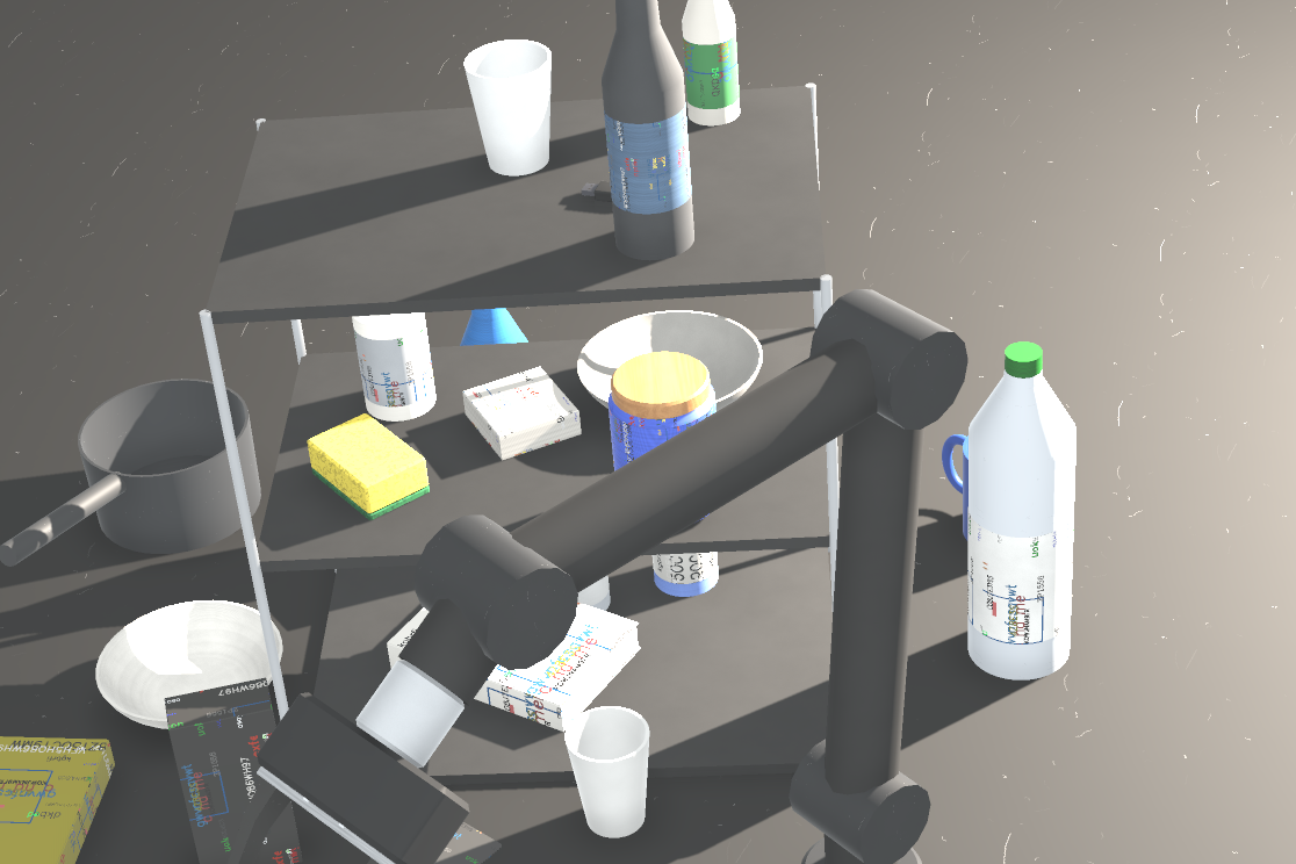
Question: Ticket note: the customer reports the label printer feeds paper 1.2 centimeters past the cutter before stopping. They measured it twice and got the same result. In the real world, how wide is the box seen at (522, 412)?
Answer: About 8 centimeters across.

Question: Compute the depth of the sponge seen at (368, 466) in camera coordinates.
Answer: 209 centimeters from the camera.

